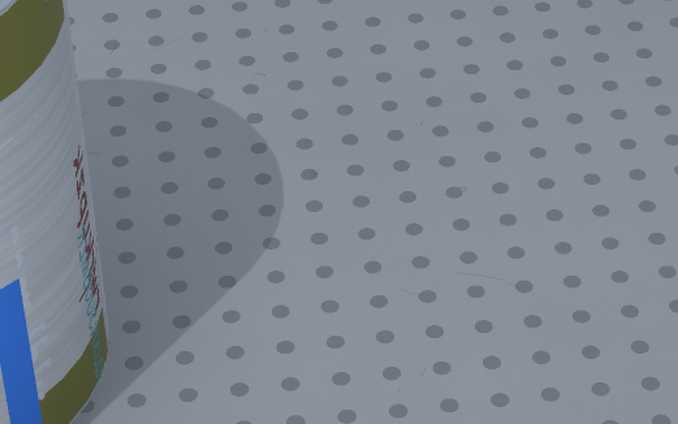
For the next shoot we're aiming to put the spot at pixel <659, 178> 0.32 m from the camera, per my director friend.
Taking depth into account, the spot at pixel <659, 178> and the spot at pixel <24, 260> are 0.153 m apart.
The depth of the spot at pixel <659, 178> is 0.508 m.
